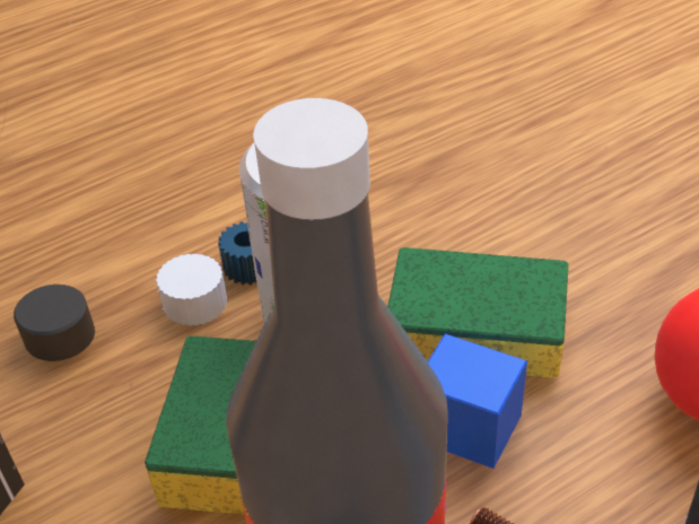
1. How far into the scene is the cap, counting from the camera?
648 mm.
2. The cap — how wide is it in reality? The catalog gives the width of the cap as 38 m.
38 m can't be right. It looks like about 38 mm.
